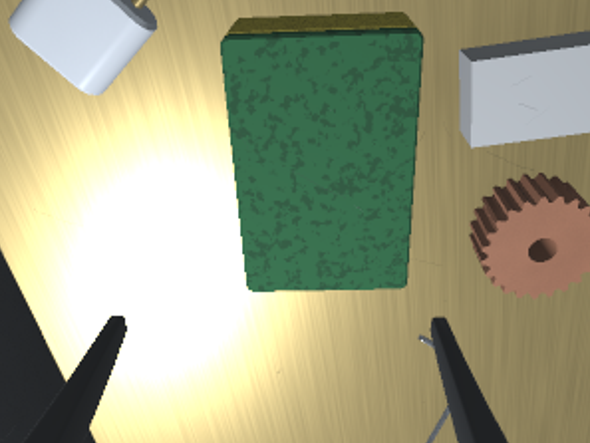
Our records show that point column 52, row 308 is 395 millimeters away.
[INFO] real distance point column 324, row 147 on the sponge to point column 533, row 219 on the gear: 130 millimeters
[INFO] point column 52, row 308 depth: 395 millimeters
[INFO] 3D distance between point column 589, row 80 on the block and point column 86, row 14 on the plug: 247 millimeters
